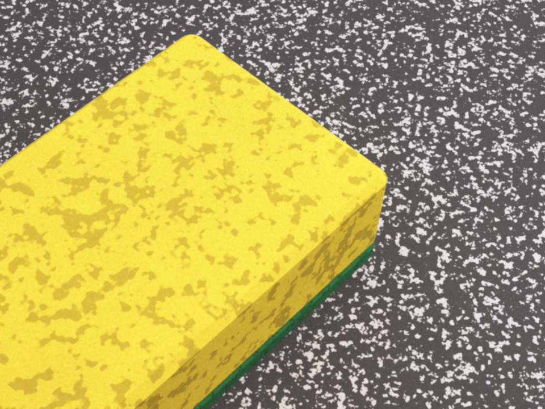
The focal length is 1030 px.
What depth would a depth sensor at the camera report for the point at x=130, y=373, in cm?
20
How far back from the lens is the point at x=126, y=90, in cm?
24.2
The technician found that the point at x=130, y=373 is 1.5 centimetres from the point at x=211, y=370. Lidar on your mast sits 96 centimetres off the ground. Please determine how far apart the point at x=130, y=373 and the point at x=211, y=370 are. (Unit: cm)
1.5
